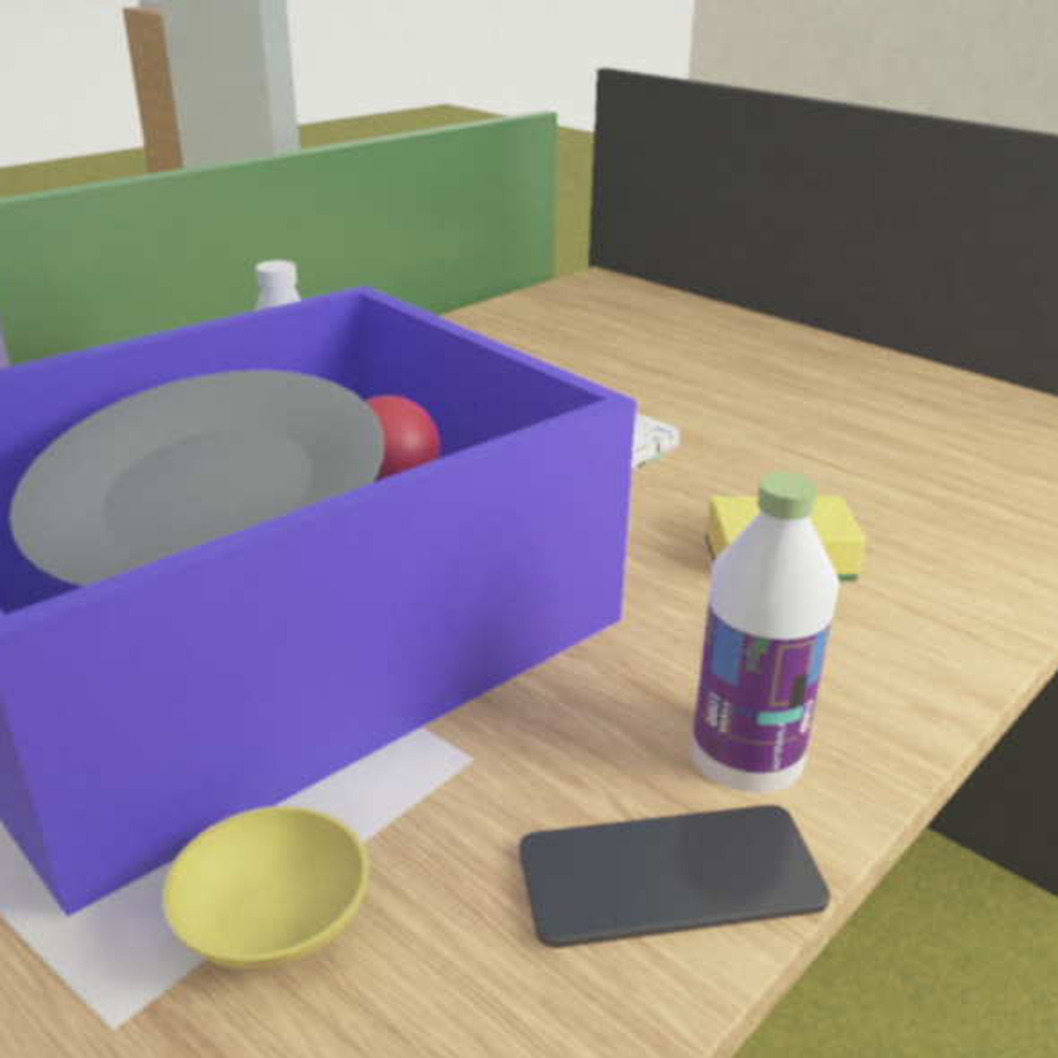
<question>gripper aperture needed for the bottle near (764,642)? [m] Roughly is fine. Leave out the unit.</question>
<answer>0.07</answer>
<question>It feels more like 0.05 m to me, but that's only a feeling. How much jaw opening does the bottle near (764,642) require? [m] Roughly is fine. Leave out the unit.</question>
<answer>0.07</answer>
